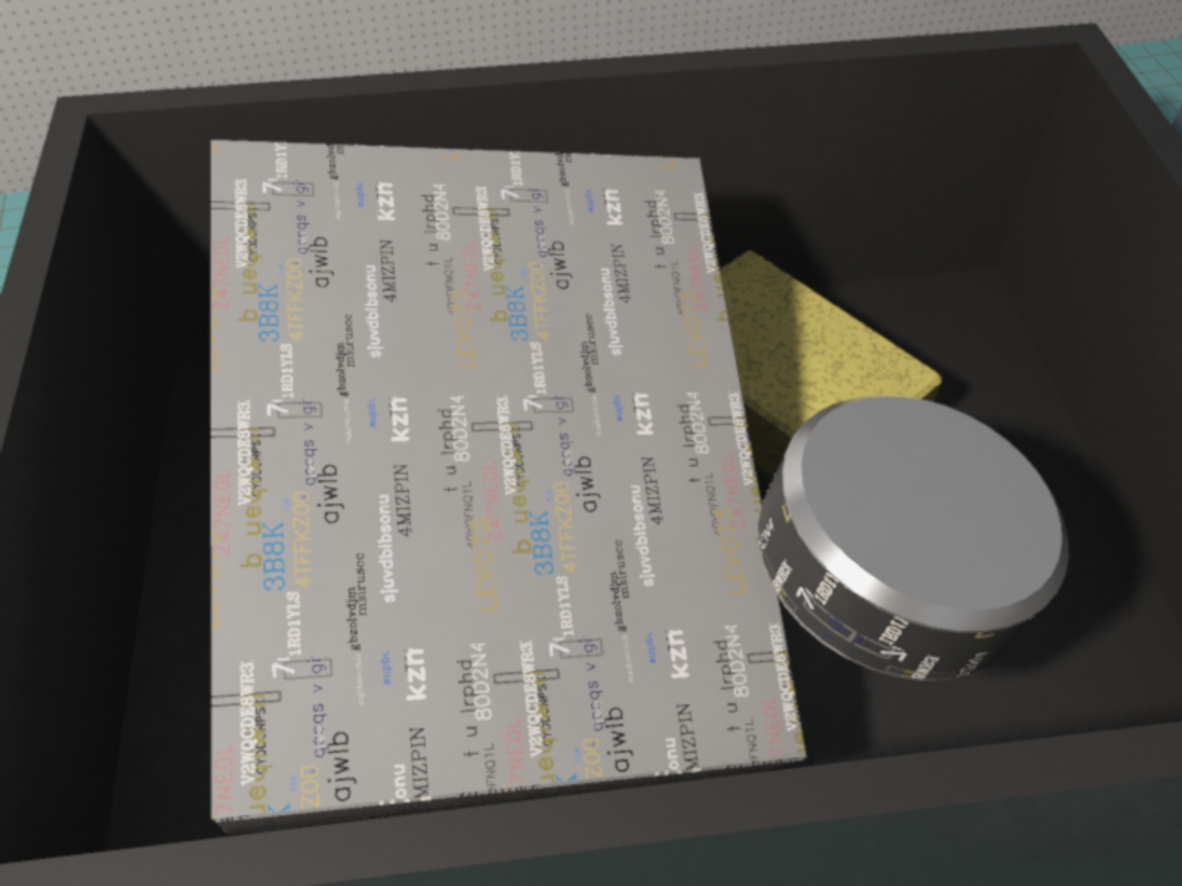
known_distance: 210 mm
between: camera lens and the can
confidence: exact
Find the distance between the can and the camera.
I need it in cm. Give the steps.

Depth = 21.0 cm (as stated)
No estimate is needed, so the answer is 21.0 cm.
